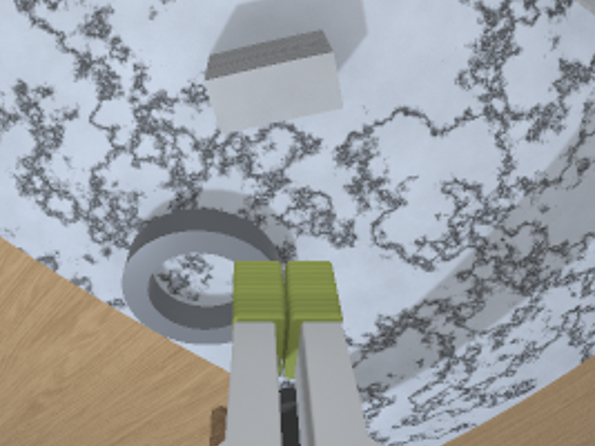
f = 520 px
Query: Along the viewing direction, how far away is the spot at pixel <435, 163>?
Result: 332 millimeters.
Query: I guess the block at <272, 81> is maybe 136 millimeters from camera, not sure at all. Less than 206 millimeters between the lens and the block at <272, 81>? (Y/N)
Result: N.
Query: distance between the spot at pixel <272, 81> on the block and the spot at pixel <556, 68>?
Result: 188 millimeters.
